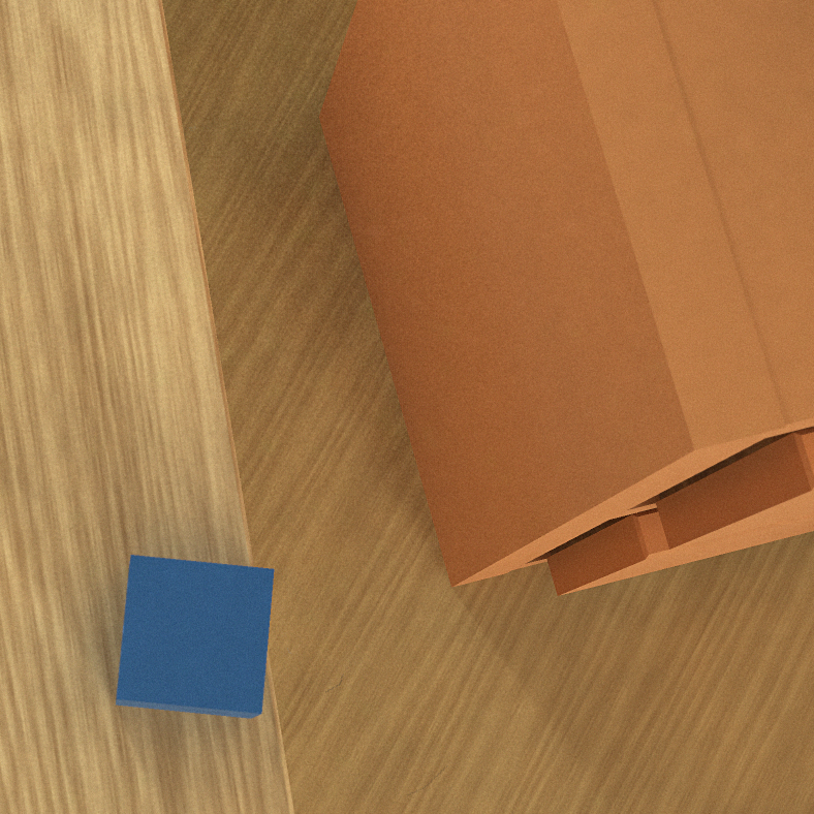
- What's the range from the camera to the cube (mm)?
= 423
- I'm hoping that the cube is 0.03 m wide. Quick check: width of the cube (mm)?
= 29
